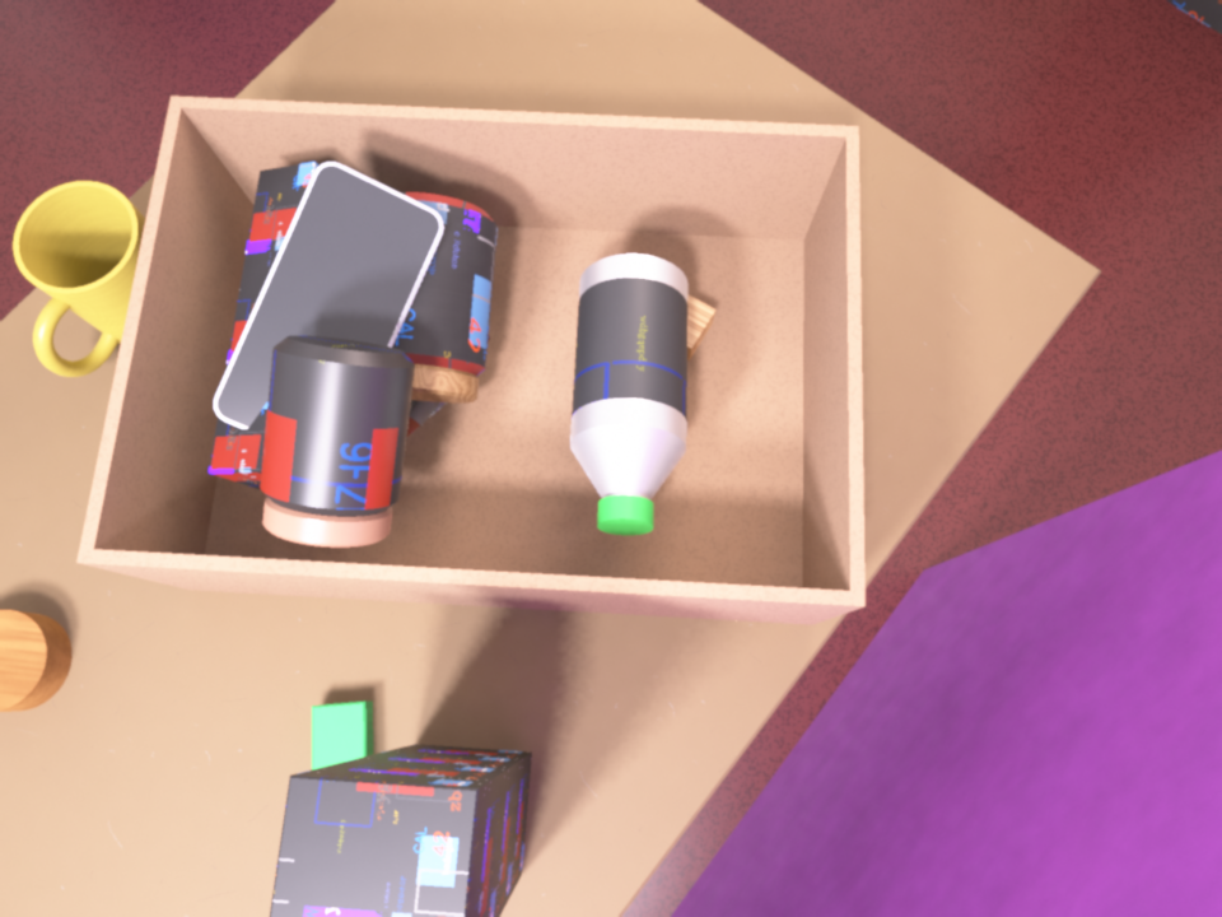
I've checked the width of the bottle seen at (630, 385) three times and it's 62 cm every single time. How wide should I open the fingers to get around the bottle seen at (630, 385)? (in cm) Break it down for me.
62 cm can't be right, so I'll go by the picture.
Distance ≈ 49.7 cm
Edge pixels: (573, 392), (686, 397)
Size in the image = √((686 − 573)² + (397 − 392)²) = 113 px
Focal length ≈ 910 px
Real size = distance × size in the image ÷ focal length = 49.7 × 113 ÷ 910 = 6.2 cm
